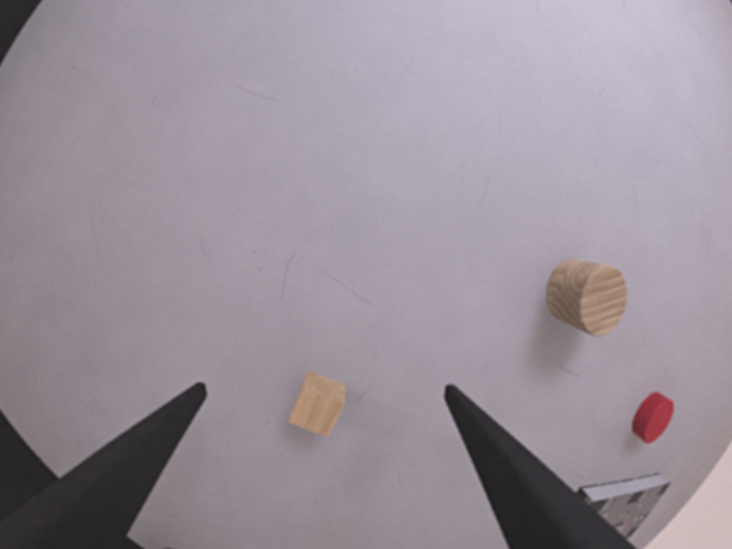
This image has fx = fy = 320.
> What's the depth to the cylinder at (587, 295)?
About 14.1 cm.
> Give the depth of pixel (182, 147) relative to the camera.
About 15.4 cm.
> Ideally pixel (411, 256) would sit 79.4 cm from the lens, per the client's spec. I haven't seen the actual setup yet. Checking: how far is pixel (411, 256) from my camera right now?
About 17 cm.
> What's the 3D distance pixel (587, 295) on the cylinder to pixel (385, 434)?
About 14.4 cm.
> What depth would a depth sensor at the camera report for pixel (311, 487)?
About 18.8 cm.
